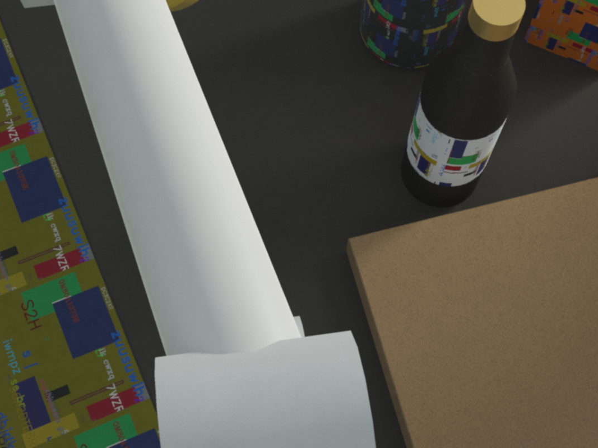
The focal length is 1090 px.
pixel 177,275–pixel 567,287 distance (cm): 44.8
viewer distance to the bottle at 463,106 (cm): 68.6
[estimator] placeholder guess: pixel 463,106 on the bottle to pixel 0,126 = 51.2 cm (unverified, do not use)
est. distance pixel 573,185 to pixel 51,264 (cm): 94.4
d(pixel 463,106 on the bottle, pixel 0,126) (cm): 110.7
